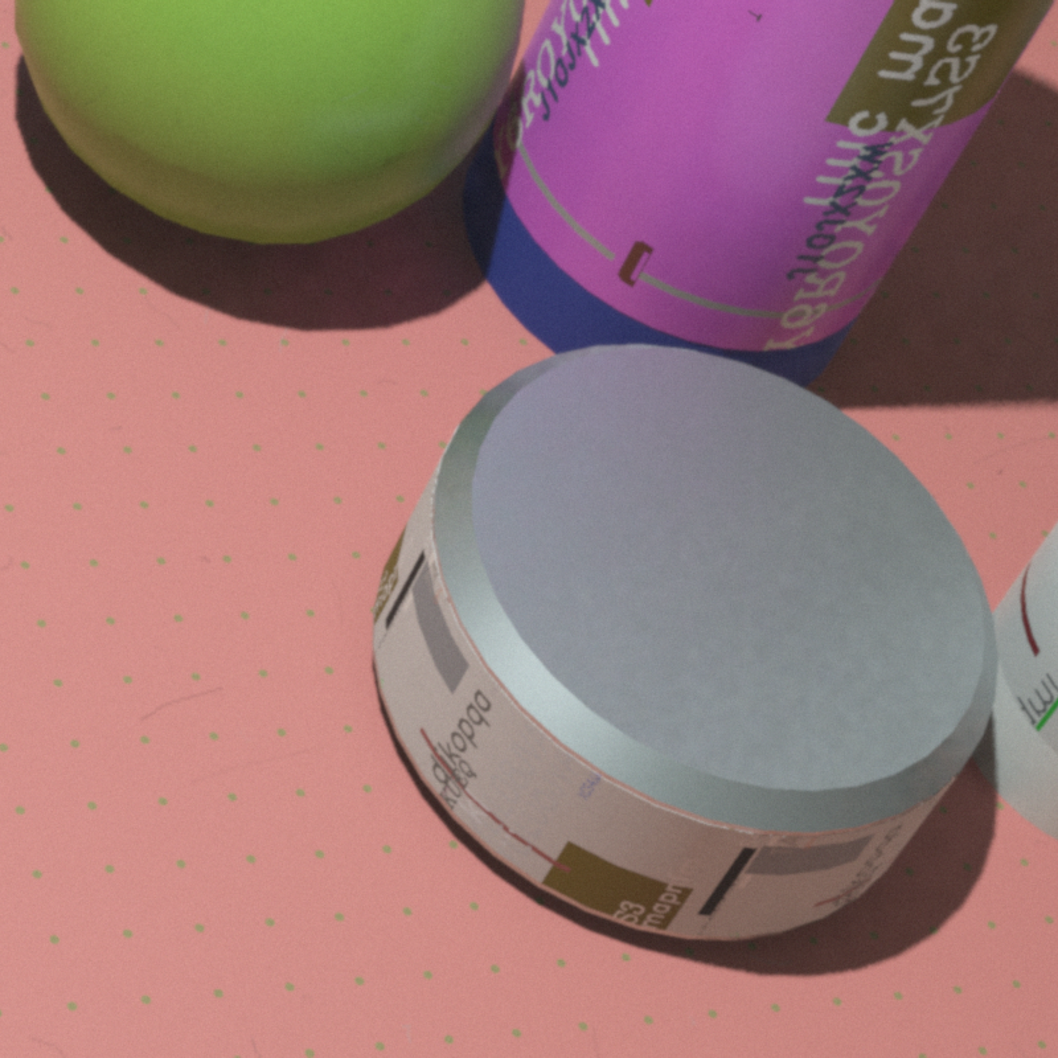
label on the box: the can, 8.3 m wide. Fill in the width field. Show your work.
8.3 m can't be right, so I'll go by the picture.
Depth ≈ 52.3 cm
Opposite edges: (416, 503), (950, 784)
Span in the image = √((950 − 416)² + (784 − 503)²) = 603 px
Focal length ≈ 3810 px
True span = depth × span in the image ÷ focal length = 52.3 × 603 ÷ 3810 = 8.3 cm
